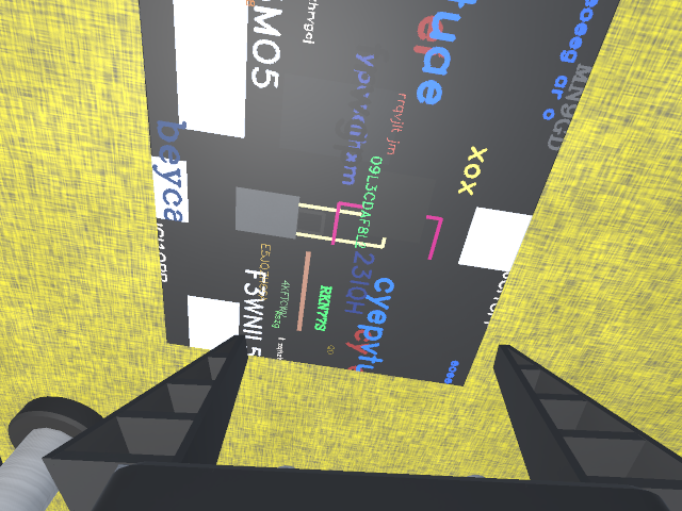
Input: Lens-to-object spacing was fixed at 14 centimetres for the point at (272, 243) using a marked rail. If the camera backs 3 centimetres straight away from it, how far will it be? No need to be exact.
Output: 17 centimetres
